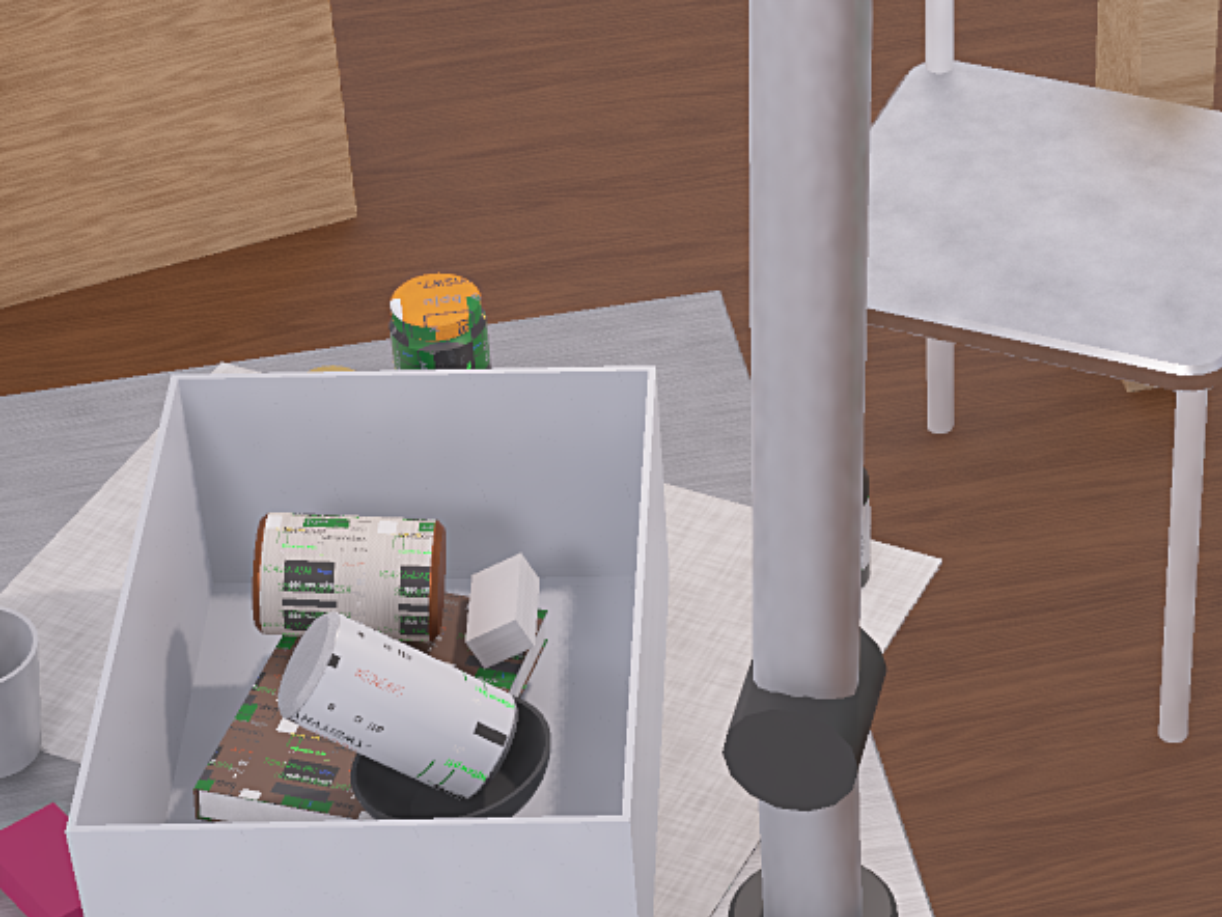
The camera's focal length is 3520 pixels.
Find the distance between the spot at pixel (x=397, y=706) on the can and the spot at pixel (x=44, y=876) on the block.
Between the spot at pixel (x=397, y=706) on the can and the spot at pixel (x=44, y=876) on the block, the distance is 0.8 ft.
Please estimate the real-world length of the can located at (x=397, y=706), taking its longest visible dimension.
Along its longest axis, the can located at (x=397, y=706) measures 0.4 ft.
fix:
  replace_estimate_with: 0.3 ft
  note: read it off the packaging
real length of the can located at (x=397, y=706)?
The span of the can located at (x=397, y=706) along its longest direction is 0.3 ft.
